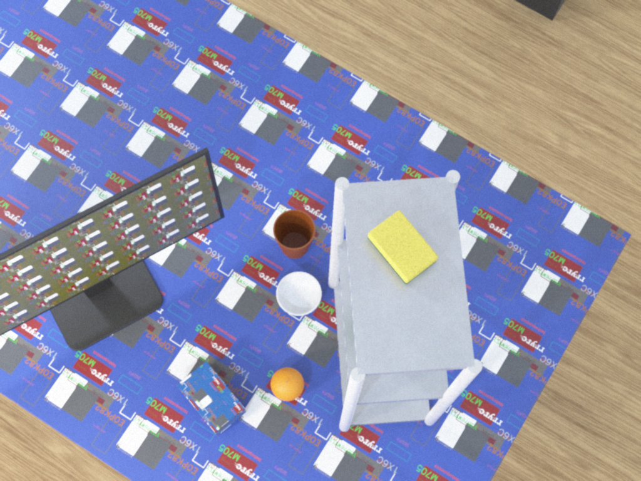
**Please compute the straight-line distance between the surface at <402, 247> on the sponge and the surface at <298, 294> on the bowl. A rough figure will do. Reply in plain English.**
In the real scene, the surface at <402, 247> on the sponge and the surface at <298, 294> on the bowl are separated by 0.7 meters, point to point.

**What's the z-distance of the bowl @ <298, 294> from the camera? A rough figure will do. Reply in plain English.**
In camera coordinates, the bowl @ <298, 294> has a depth of 2.2 meters.

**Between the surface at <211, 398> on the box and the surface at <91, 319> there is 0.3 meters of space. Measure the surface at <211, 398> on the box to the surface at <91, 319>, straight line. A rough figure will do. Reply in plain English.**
Between the surface at <211, 398> on the box and the surface at <91, 319>, the distance is 0.3 meters.

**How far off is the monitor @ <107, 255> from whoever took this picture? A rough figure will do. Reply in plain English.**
Along the camera's viewing axis, the monitor @ <107, 255> is 1.9 meters out.

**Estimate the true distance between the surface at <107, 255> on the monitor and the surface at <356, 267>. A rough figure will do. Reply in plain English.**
Measured in 3D, the distance from the surface at <107, 255> on the monitor to the surface at <356, 267> is 0.6 meters.

